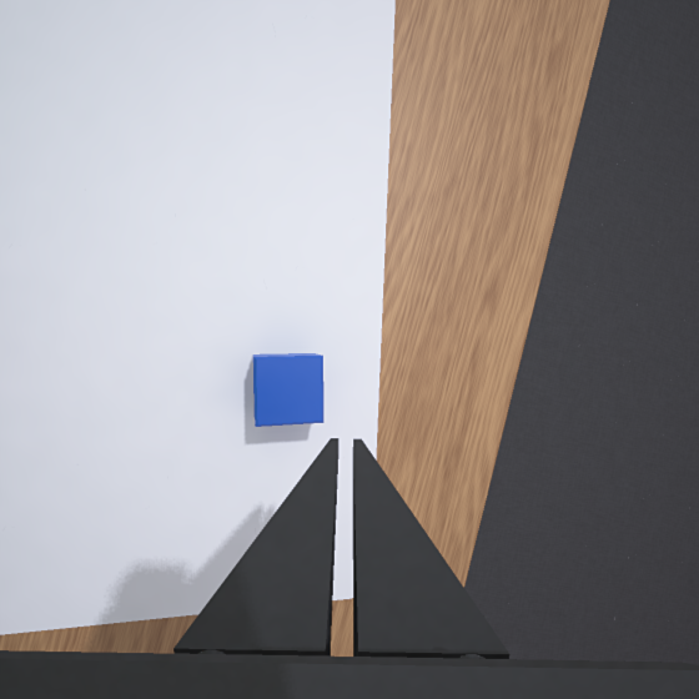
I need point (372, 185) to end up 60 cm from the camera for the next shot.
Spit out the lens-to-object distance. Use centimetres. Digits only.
29.6
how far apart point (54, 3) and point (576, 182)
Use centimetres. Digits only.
127.5
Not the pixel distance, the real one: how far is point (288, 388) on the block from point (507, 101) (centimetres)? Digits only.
26.7
